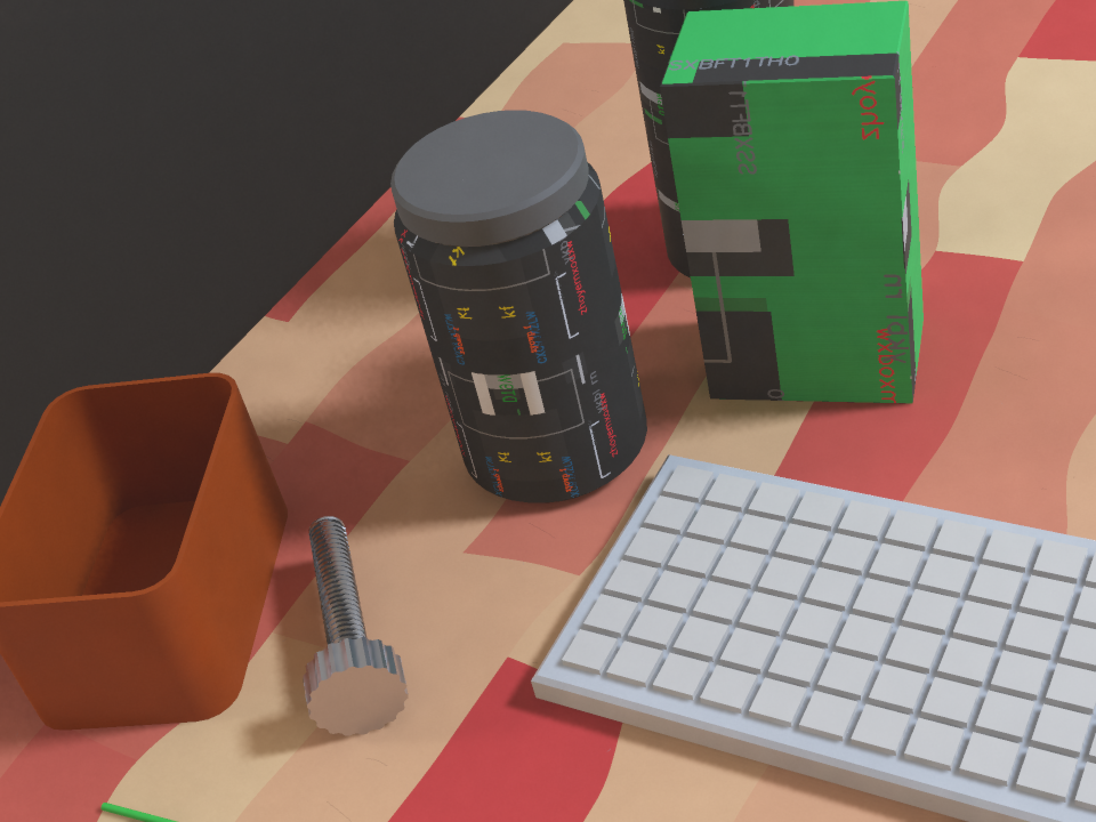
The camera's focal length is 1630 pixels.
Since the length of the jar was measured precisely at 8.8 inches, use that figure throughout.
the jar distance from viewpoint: 33.4 inches.
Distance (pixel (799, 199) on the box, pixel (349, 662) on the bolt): 13.5 inches.
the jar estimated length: 8.8 inches.
